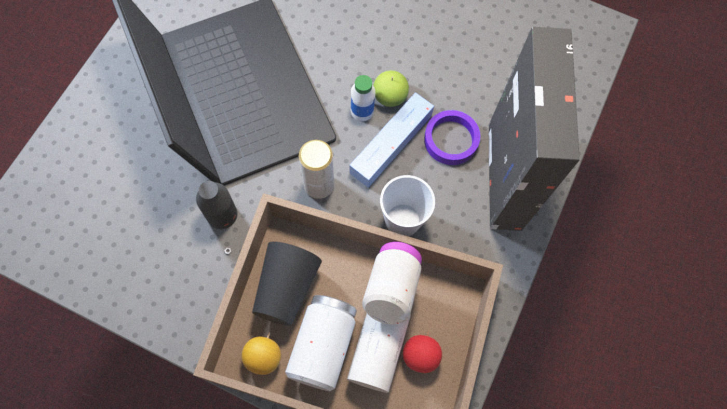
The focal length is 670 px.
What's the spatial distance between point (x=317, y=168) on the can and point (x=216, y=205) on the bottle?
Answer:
around 0.17 meters
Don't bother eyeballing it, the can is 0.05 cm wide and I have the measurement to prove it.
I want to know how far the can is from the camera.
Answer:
around 1.034 meters
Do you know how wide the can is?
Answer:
That 0.05 cm doesn't fit this picture. I'd estimate 0.05 meters.
